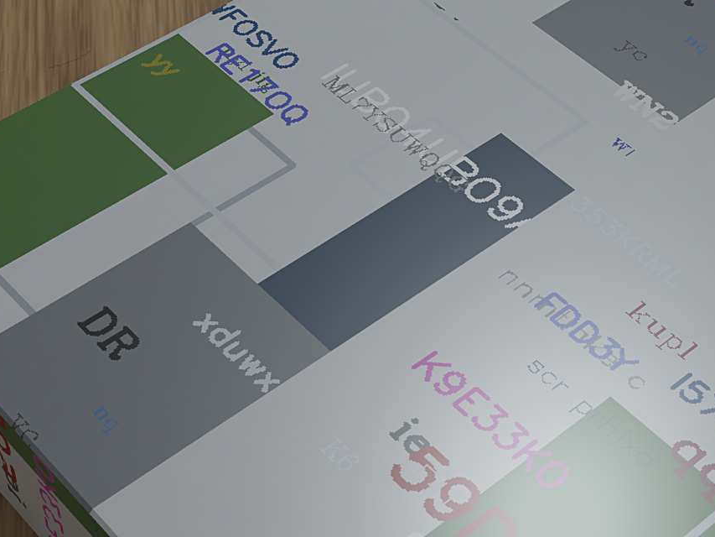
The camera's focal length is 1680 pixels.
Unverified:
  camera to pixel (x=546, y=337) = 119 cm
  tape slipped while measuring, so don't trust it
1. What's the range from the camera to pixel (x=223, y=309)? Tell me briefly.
Pixel (x=223, y=309) is at a depth of 33 cm.
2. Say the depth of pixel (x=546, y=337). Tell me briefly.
The z-distance from the camera to pixel (x=546, y=337) is 32 cm.
